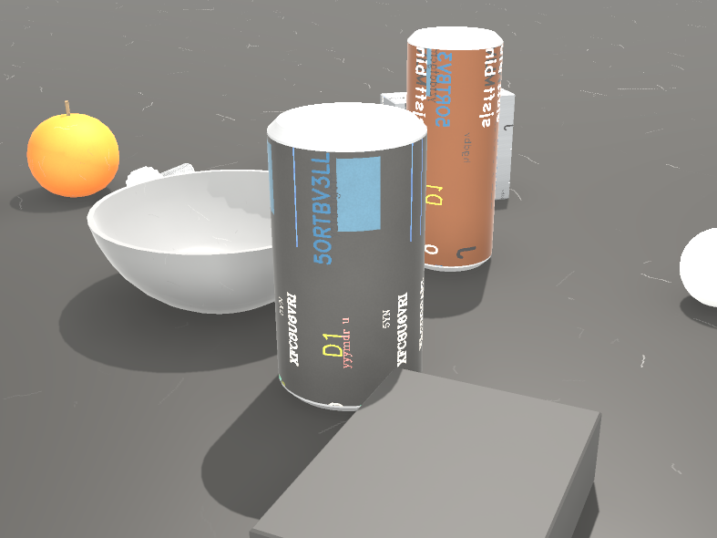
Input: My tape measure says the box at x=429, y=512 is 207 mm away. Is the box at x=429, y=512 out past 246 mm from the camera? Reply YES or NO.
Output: NO
